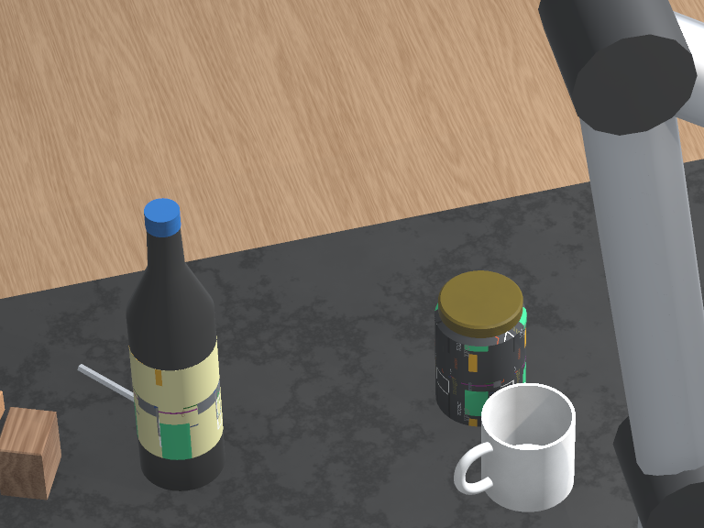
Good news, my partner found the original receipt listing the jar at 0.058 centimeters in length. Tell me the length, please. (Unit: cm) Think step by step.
0.058 centimeters can't be right, so I'll go by the picture.
Distance ~ 316.9 cm
Endpoints: (480, 270), (480, 425)
Span in the image = 425 - 270 = 155 px
Focal length ~ 3550 px
Physical span = distance * span in the image / focal length = 316.9 * 155 / 3550 = 13.8 cm
